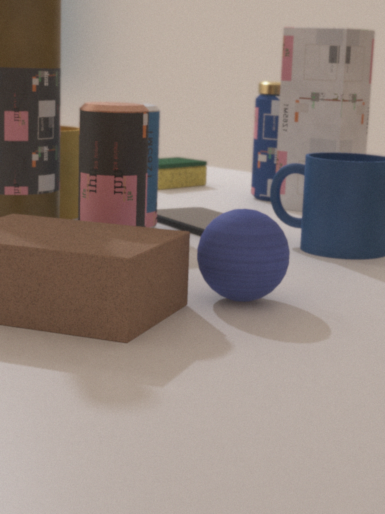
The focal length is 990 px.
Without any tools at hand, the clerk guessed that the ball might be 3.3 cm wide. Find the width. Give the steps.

Depth ~ 70.3 cm
Opposite edges: (197, 255), (289, 255)
Apparent size = 289 - 197 = 92 px
True size = depth * apparent size / focal length = 70.3 * 92 / 990 = 6.5 cm
